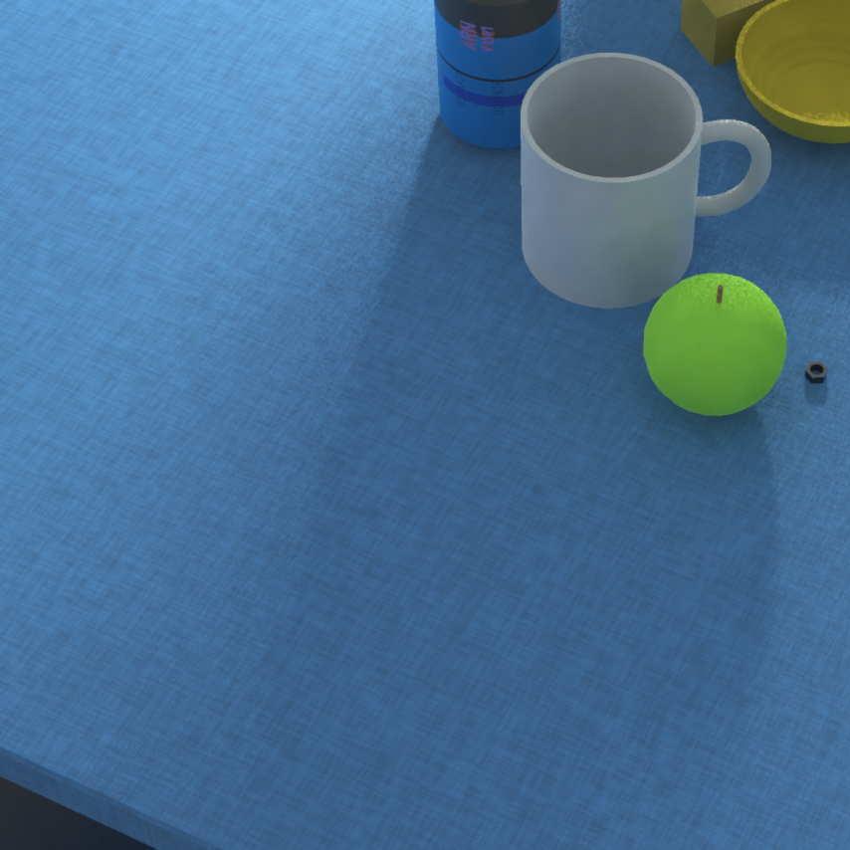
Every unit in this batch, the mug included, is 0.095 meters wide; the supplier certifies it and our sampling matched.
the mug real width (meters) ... 0.095
